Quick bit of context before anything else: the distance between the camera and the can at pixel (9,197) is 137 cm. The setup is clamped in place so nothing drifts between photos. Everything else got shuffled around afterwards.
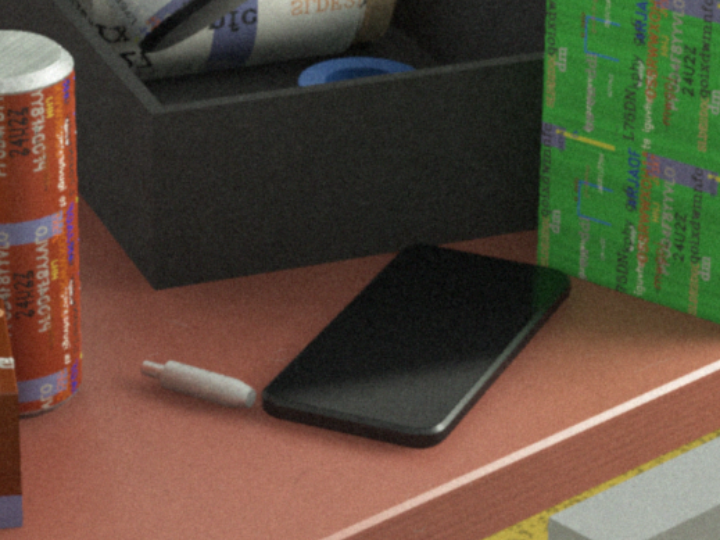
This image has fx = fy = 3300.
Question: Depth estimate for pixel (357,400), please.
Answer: roughly 142 cm

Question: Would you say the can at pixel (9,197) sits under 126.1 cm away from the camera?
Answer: nope

